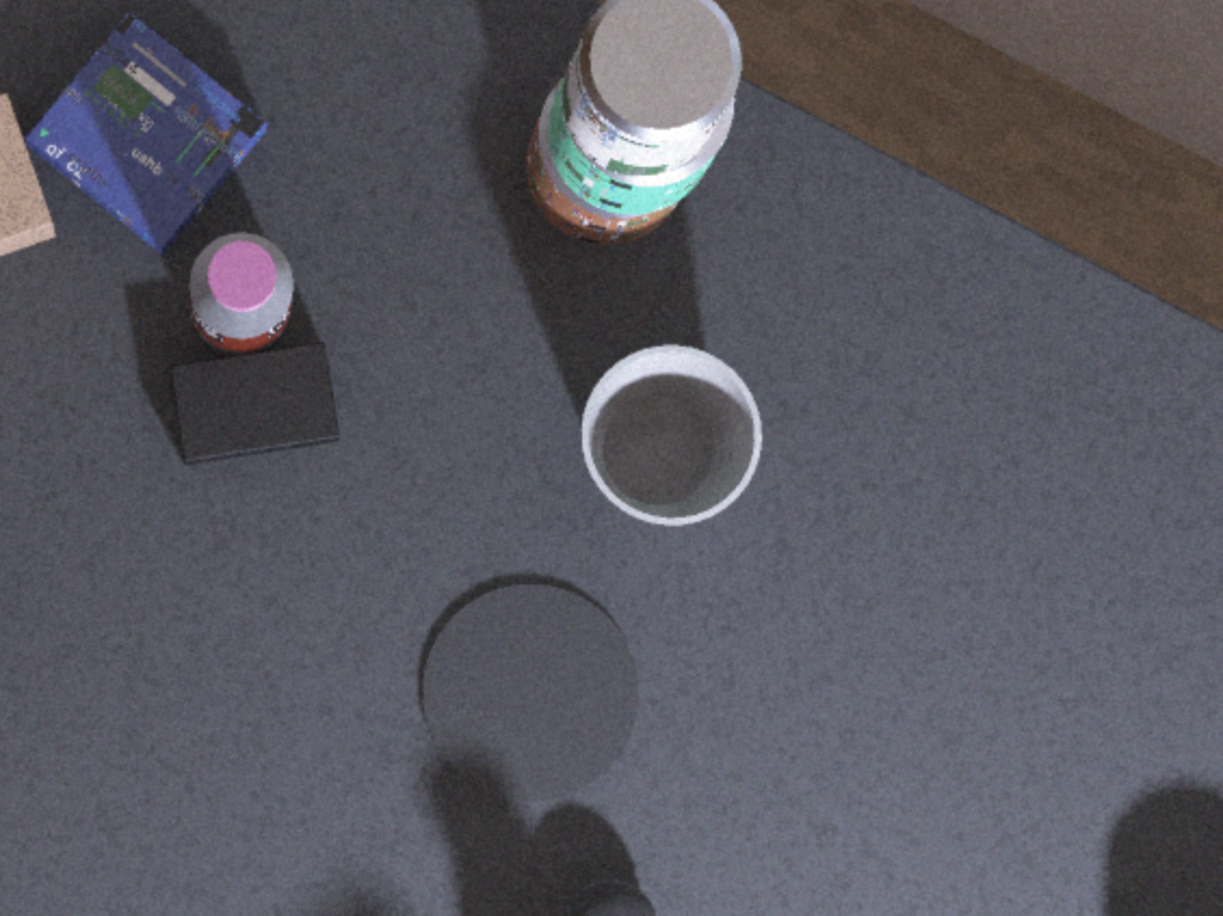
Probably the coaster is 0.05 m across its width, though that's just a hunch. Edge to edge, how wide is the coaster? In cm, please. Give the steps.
Distance ≈ 277.5 cm
Endpoints: (423, 692), (637, 692)
Size in the image = 637 - 423 = 214 px
Focal length ≈ 6070 px
True size = distance · size in the image / focal length = 277.5 · 214 / 6070 = 9.8 cm
